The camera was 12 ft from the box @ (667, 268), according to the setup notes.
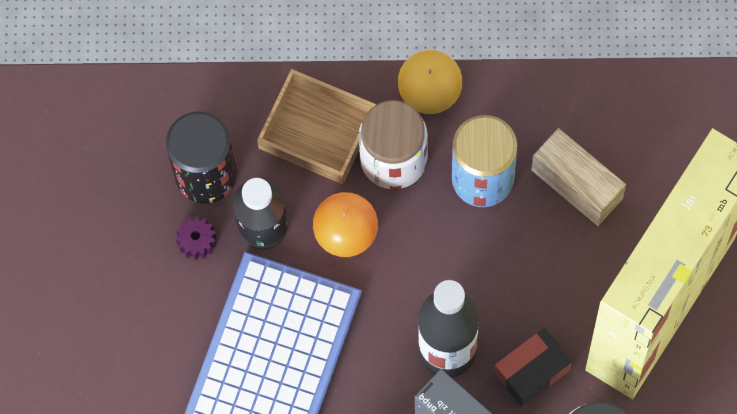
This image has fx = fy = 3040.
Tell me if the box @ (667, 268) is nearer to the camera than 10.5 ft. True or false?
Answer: false
